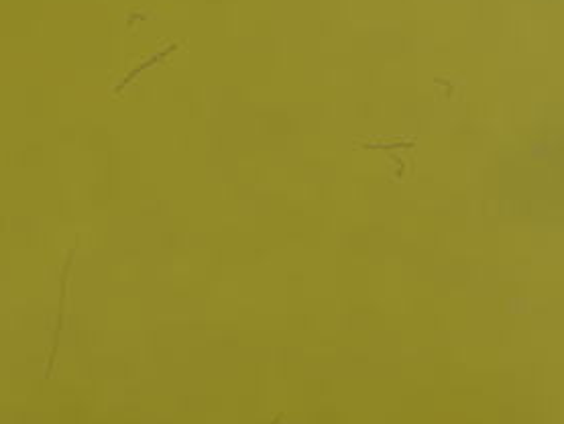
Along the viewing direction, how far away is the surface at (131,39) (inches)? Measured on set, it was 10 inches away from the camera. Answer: 10 inches
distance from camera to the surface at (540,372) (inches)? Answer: Approximately 9.5 inches
